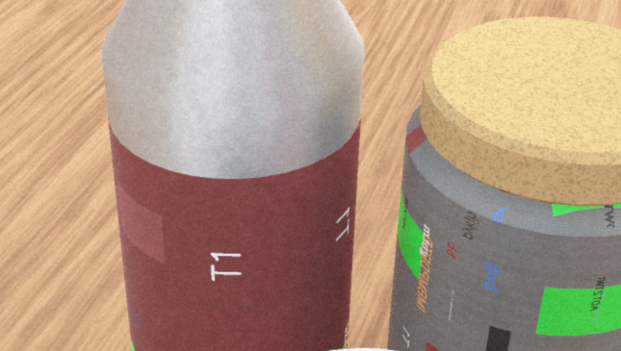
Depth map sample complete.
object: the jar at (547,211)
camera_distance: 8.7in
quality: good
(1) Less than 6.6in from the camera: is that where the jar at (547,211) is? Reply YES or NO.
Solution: NO
